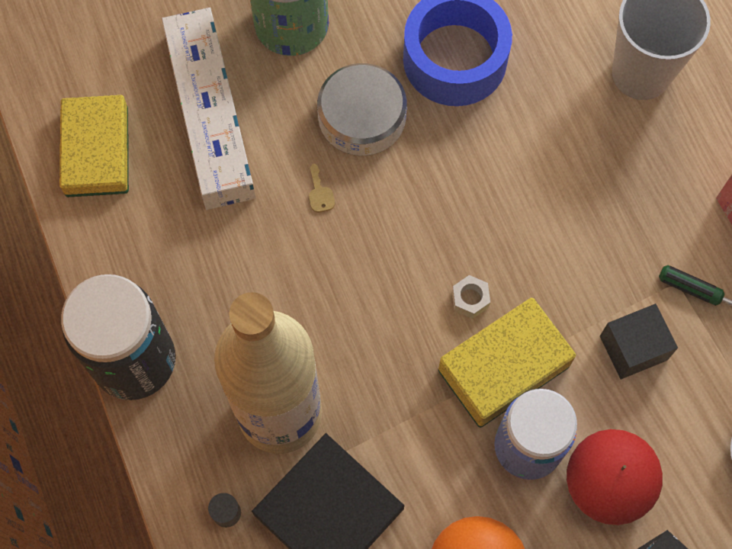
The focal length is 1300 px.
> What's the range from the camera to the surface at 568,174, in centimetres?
124.2
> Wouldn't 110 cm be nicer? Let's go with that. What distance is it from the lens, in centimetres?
124.2
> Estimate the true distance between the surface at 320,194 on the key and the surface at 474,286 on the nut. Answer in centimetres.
17.1
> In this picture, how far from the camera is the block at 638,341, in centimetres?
114.2
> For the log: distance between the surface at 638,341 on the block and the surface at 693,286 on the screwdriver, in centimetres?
8.9
